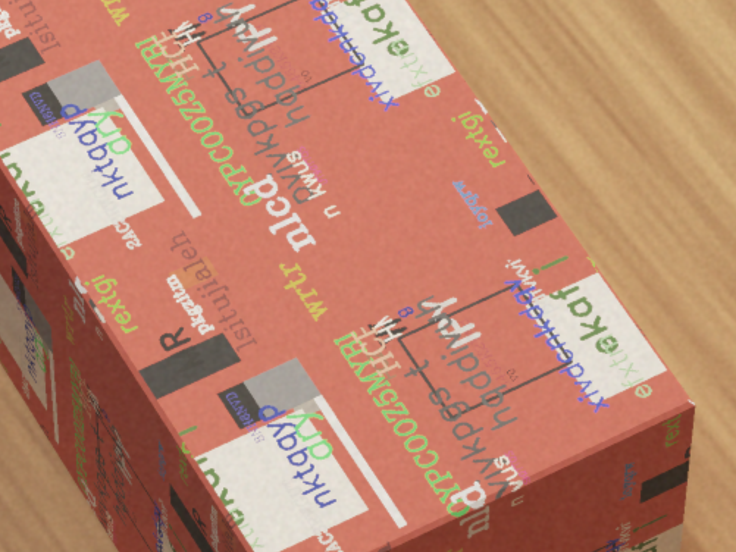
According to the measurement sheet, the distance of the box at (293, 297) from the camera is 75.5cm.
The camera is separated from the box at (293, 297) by 75.5cm.
